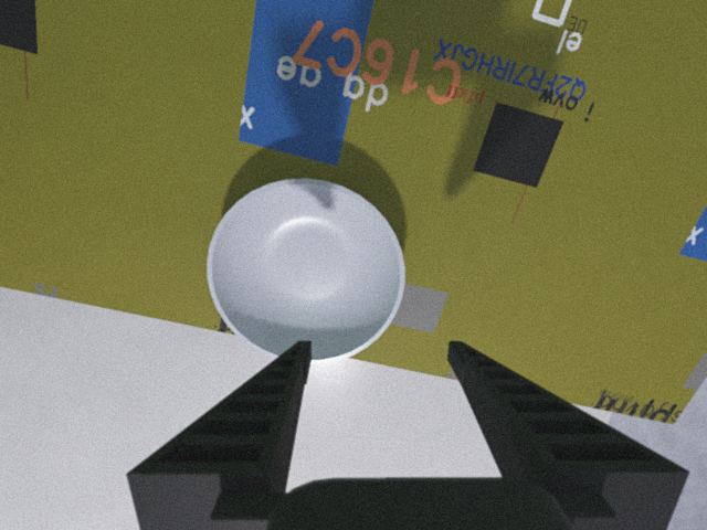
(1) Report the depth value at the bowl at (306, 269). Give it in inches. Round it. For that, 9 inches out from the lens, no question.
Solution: 9 inches
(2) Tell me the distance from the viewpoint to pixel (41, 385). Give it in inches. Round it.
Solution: 10 inches
